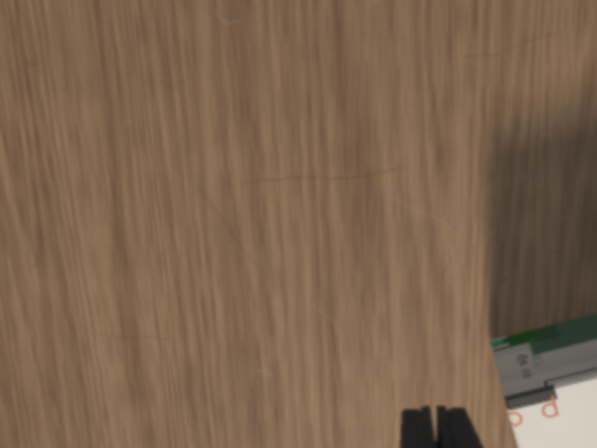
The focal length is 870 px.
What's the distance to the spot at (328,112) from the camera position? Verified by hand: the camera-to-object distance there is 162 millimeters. From what you told me, 162 millimeters.
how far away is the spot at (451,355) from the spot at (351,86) 60 millimeters
